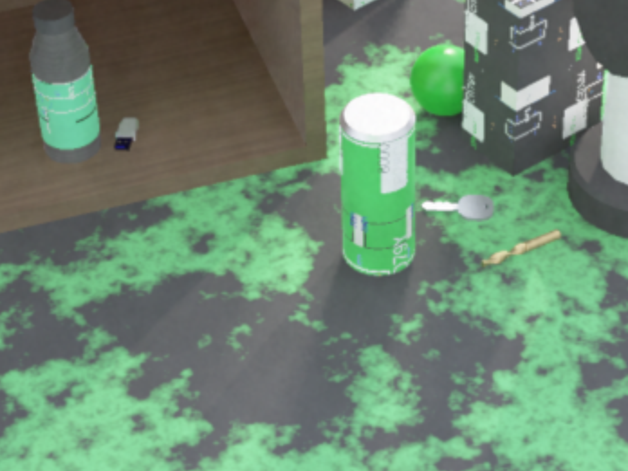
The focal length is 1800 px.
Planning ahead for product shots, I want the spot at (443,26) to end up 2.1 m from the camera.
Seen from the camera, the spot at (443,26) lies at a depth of 1.55 m.
